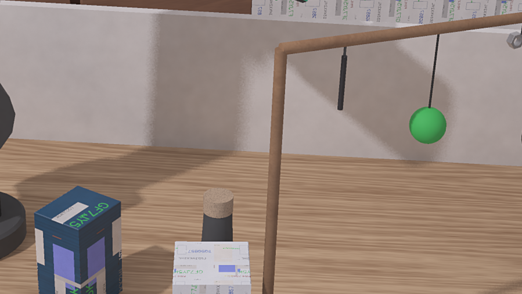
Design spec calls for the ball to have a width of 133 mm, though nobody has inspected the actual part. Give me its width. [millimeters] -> 39 mm.
